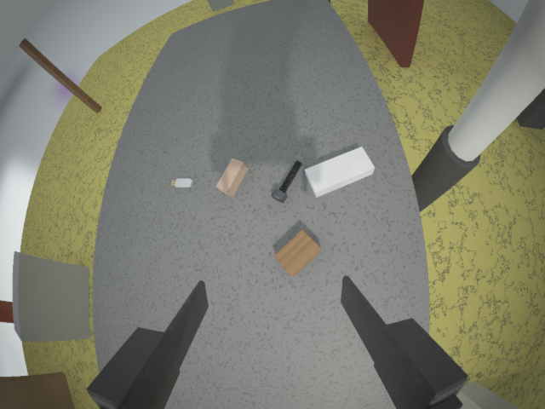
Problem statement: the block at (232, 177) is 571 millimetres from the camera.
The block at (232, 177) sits 571 millimetres from the camera.
